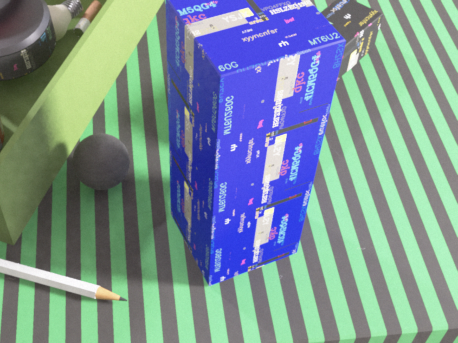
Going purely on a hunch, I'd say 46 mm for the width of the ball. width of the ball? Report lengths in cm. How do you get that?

Depth ~ 50.5 cm
Edges: (72, 161), (129, 161)
Span in the image = 129 - 72 = 57 px
Focal length ~ 690 px
Actual span = depth * span in the image / focal length = 50.5 * 57 / 690 = 4.2 cm
